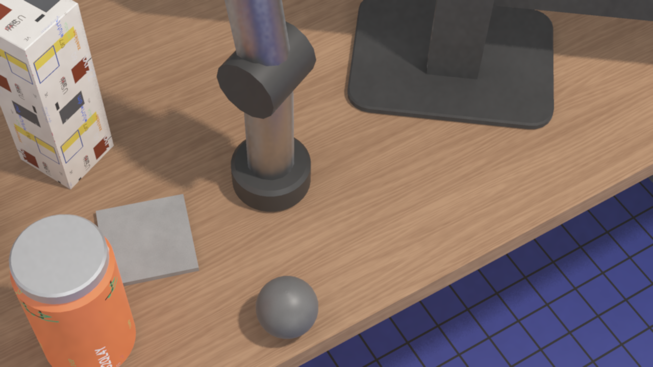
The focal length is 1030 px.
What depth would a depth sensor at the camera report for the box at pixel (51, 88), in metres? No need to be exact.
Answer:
Approximately 0.92 meters
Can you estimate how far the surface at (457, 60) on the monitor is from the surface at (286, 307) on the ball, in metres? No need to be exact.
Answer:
Approximately 0.35 meters
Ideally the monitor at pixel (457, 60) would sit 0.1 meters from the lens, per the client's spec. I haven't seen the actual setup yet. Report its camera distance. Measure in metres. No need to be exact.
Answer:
Approximately 1.09 meters
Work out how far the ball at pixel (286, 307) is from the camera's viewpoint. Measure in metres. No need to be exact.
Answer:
Approximately 0.9 meters
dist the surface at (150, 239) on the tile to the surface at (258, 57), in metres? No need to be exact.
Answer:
Approximately 0.24 meters
